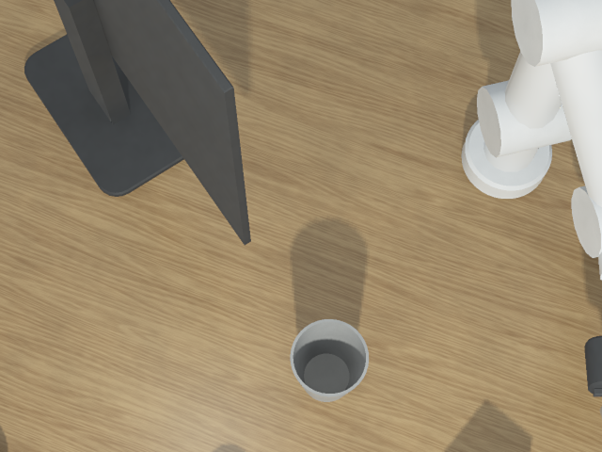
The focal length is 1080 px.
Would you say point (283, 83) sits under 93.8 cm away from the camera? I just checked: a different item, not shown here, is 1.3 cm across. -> Nope.
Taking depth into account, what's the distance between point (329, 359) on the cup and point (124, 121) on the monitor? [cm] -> 37.6 cm.
